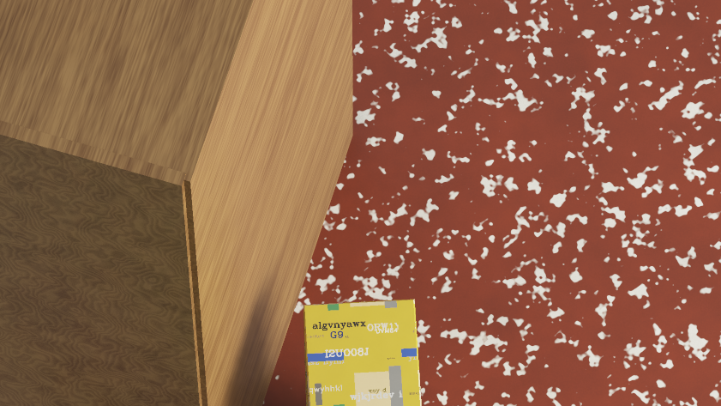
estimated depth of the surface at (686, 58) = 3.4 meters
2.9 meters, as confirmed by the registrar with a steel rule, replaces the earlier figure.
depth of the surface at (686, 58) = 2.9 meters
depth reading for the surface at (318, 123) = 2.7 meters
